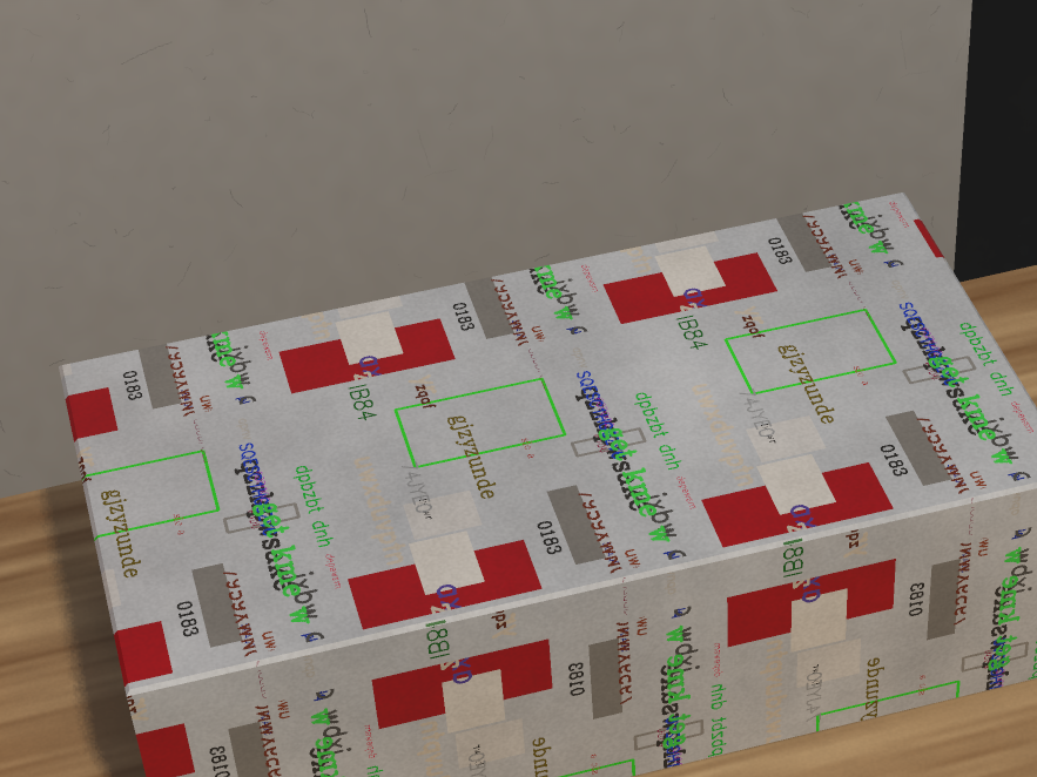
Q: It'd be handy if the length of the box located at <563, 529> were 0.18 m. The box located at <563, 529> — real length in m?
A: 0.182 m.
